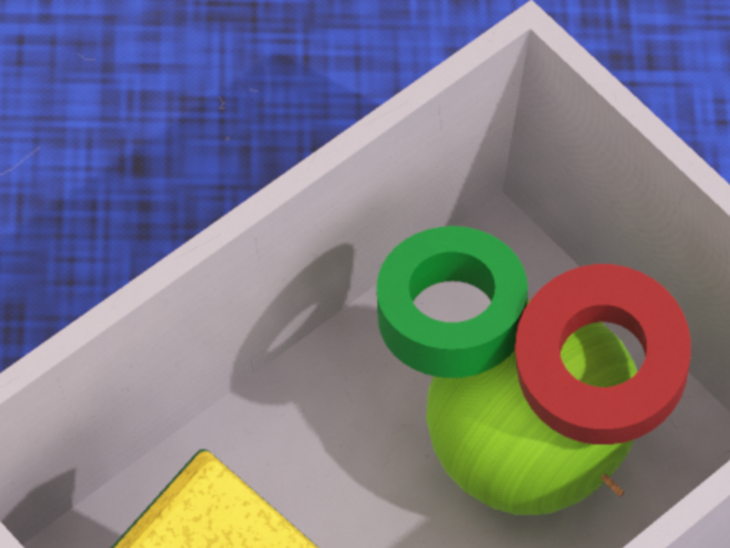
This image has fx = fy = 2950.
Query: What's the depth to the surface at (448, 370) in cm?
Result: Looks like 108.5 cm.
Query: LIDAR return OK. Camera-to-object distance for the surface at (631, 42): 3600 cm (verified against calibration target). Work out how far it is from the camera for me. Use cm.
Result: 3600 cm can't be right. It looks like about 127.3 cm.
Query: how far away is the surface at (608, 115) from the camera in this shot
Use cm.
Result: That's 111.7 cm.
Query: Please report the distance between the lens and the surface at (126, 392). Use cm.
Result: Around 110.2 cm.
